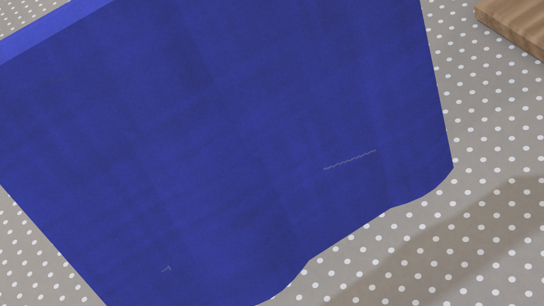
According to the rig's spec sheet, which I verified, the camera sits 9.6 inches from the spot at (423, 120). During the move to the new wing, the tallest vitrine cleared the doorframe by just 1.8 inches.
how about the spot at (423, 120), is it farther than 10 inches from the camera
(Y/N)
N.
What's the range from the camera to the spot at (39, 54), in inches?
6.7
